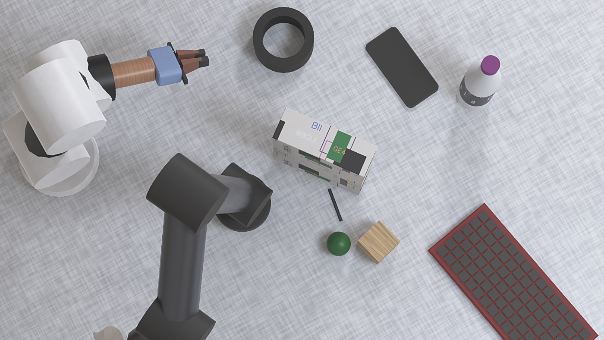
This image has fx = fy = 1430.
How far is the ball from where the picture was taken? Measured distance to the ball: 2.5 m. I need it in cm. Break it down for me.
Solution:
Depth ≈ 250.0 cm (as stated)
No estimate is needed, so the answer is 250.0 cm.
